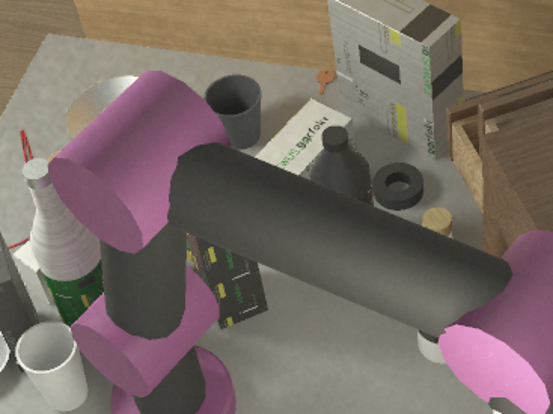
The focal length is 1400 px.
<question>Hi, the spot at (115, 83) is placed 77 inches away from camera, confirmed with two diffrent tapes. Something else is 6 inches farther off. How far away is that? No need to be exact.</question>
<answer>Going by the figure you gave, it's 83 inches.</answer>
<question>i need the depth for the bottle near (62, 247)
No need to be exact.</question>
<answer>Measured from the camera, the bottle near (62, 247) is 61 inches away.</answer>
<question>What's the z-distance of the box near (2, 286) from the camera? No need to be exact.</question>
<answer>The camera sees the box near (2, 286) at a depth of 61 inches.</answer>
